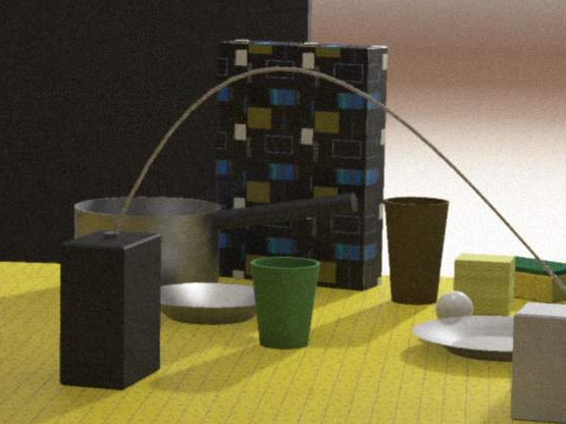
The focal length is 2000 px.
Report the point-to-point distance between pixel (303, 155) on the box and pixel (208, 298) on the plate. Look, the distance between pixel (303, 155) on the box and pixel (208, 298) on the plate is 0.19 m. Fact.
Between pixel (303, 155) on the box and pixel (208, 298) on the plate, the distance is 0.19 m.
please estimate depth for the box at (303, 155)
The z-distance from the camera to the box at (303, 155) is 1.9 m.
